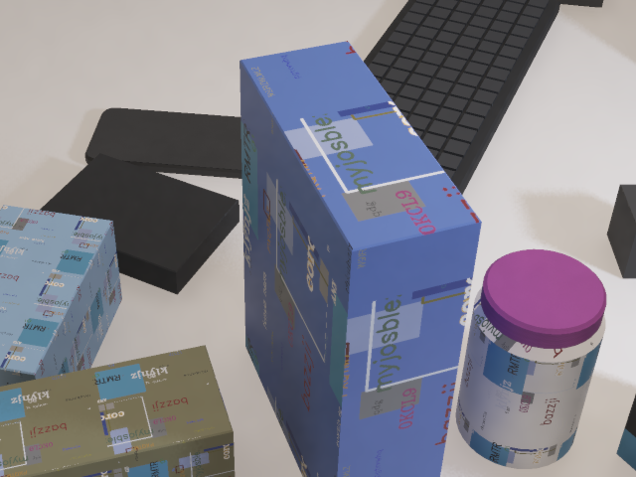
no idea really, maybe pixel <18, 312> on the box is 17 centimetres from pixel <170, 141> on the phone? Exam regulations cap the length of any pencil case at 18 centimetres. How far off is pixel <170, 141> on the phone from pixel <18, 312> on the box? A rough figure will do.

The distance is about 27 centimetres.

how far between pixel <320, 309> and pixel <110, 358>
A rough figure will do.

Estimated: 23 centimetres.

